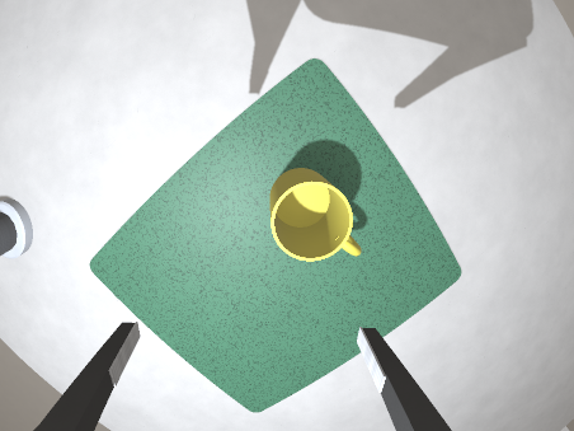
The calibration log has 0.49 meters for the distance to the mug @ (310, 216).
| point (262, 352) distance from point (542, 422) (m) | 1.116 |
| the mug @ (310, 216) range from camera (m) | 0.49 |
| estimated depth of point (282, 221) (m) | 0.485 |
